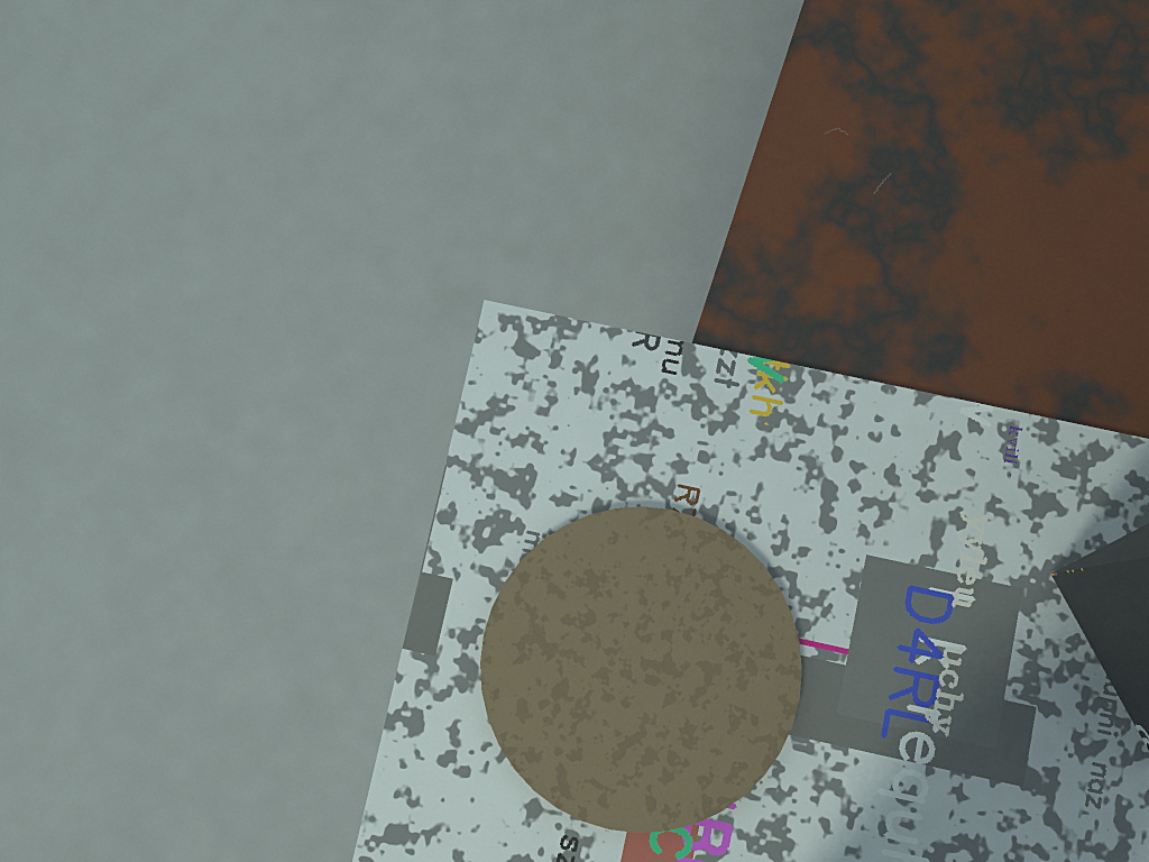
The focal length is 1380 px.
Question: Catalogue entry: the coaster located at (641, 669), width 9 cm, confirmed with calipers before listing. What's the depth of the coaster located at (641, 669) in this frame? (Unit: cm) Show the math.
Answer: True size: about 9.0 cm (your figure)
Edge pixels: (526, 555), (755, 783)
Apparent size = sqrt((755 - 526)^2 + (783 - 555)^2) = 323 px
Distance = focal length * true size / apparent size = 1380 * 9.0 / 323 = 38.5 cm
